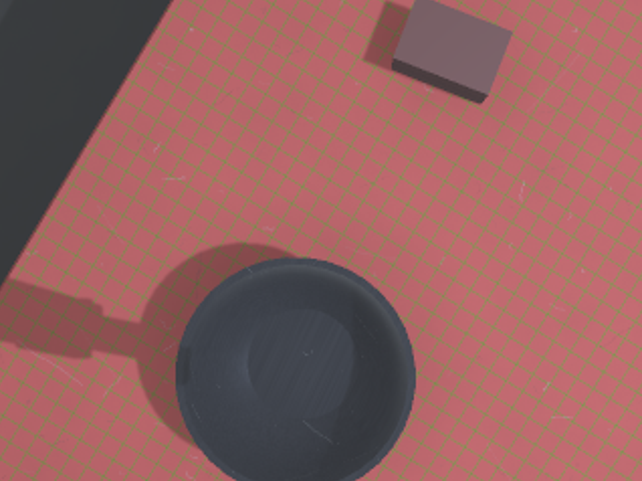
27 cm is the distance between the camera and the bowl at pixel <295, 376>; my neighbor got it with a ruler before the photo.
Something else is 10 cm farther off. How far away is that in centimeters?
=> 37 cm
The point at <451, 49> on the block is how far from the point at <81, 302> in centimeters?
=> 19.3 cm
